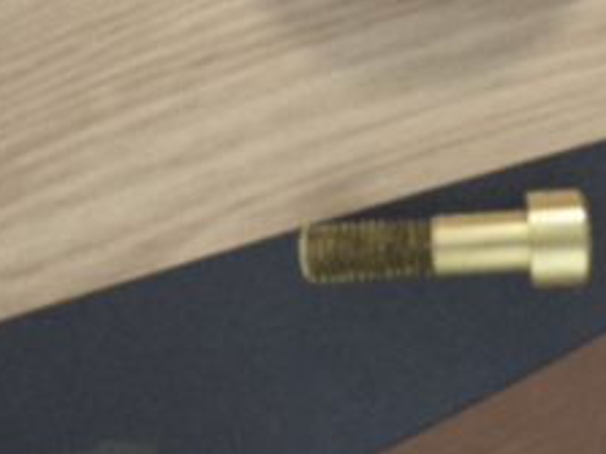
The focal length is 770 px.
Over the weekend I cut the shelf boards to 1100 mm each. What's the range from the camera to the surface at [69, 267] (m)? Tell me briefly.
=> 0.3 meters, roughly.
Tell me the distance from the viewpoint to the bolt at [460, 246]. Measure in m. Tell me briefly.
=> Depth: 0.237 meters.
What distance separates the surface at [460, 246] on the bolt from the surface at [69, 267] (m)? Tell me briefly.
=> ~0.157 meters
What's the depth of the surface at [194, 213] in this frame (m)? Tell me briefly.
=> Its depth is about 0.284 meters.
